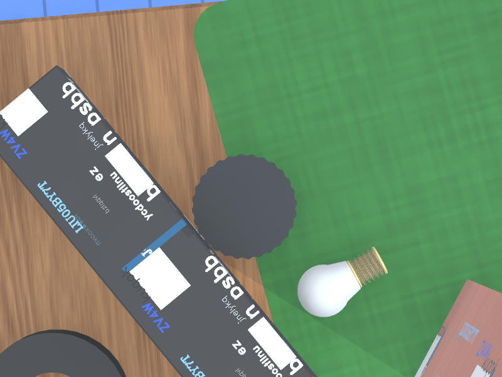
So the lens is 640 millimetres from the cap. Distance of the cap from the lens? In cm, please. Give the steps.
Depth = 64.0 cm (your figure)
There's nothing to calculate: the depth is 64.0 cm.
